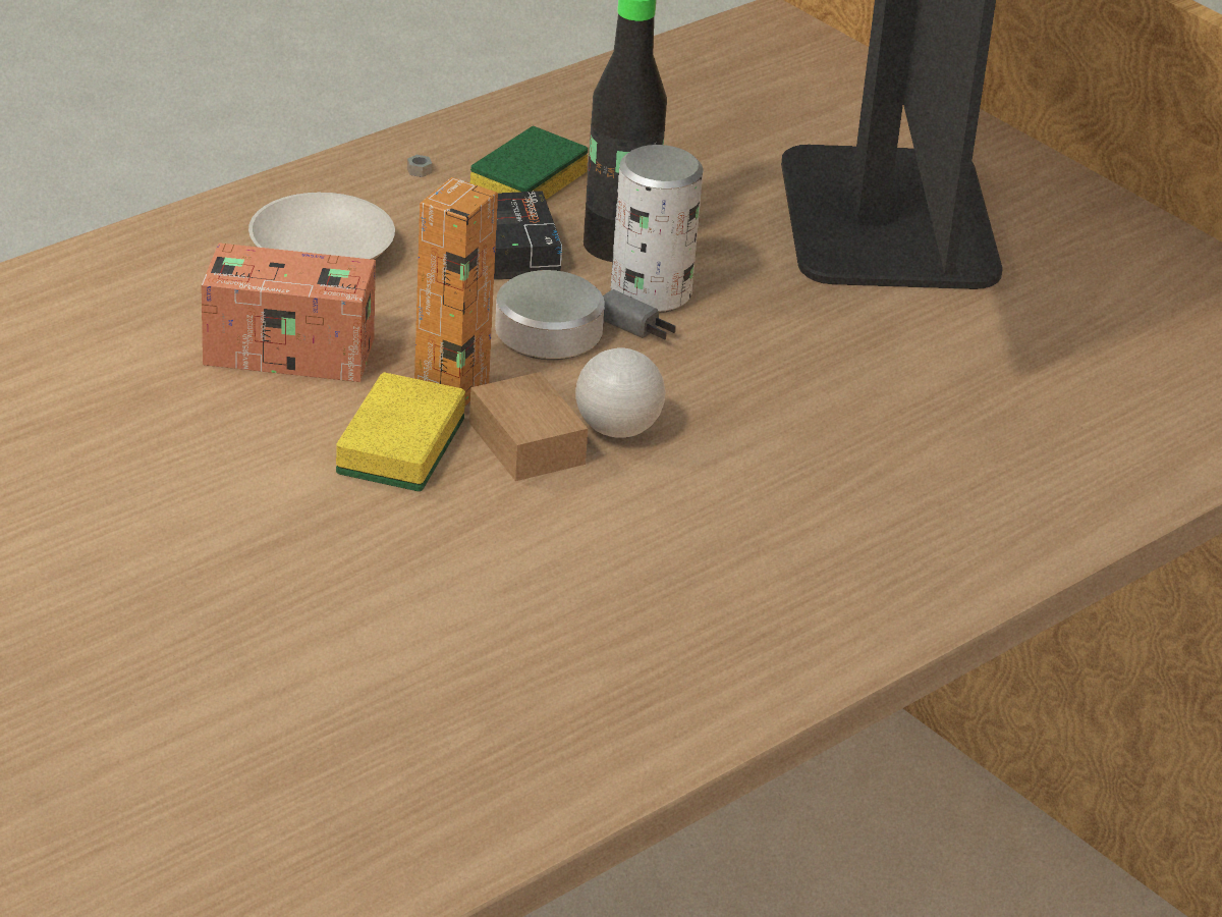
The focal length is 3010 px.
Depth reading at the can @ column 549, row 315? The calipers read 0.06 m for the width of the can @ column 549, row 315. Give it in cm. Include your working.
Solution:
Actual size ≈ 6.0 cm (your figure)
Edges: (496, 312), (603, 317)
Size in the image = √((603 − 496)² + (317 − 312)²) = 107 px
Distance from the camera = focal length × actual size ÷ size in the image = 3010 × 6.0 ÷ 107 = 168.8 cm
